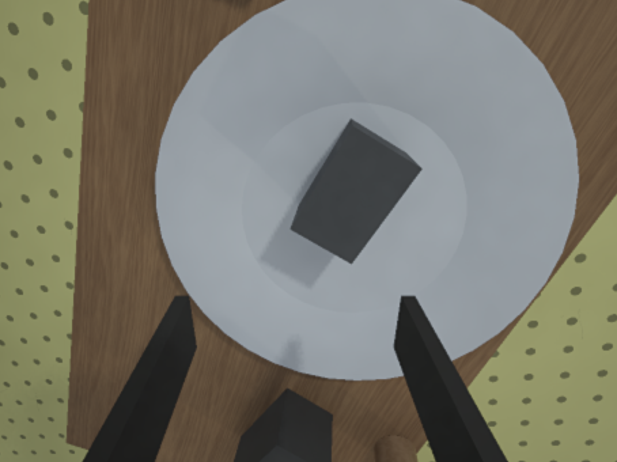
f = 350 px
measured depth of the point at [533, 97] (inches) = 6.3
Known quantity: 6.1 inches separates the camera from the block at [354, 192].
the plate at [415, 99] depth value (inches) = 6.7
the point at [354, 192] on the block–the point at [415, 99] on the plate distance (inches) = 2.3
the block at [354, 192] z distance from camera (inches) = 6.1
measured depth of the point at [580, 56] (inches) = 6.5
